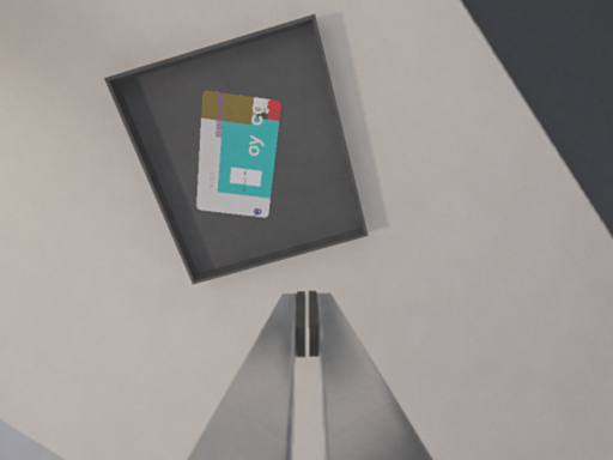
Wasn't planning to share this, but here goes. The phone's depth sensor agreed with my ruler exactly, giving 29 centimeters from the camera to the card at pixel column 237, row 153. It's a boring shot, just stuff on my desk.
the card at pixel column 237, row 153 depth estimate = 29 centimeters
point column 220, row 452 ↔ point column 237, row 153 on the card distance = 24.6 centimeters
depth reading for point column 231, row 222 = 30.8 centimeters
